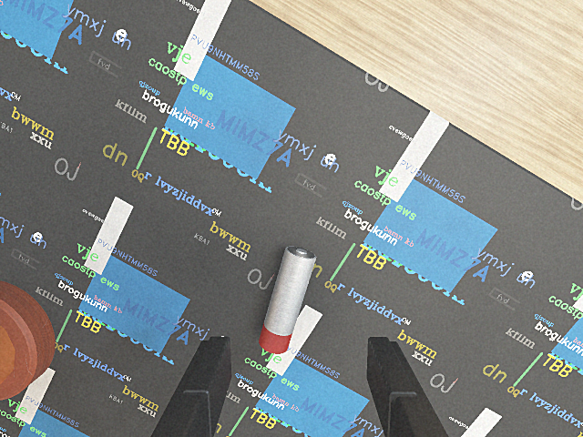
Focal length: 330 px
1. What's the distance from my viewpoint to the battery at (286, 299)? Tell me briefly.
Roughly 21.1 cm.
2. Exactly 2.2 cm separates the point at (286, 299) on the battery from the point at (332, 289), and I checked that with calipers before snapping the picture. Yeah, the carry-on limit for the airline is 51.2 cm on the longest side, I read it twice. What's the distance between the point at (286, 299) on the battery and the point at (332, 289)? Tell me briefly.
2.2 cm, going by the figure you gave.
